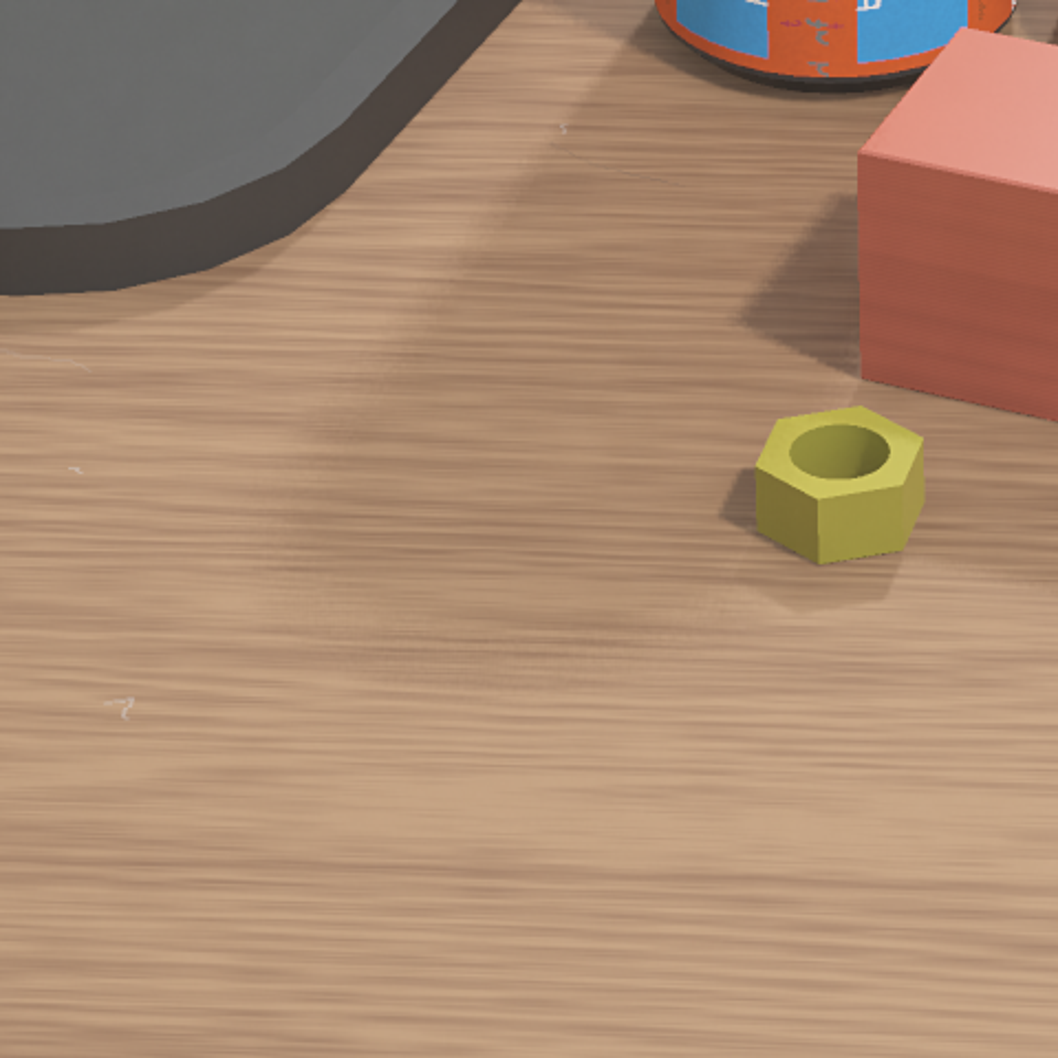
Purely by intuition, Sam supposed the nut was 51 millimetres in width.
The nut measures 21 millimetres across.
